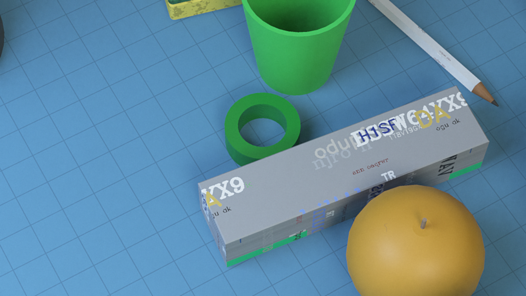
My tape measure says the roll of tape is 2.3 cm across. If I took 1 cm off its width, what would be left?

Going by the figure you gave, it's 1.3 cm.

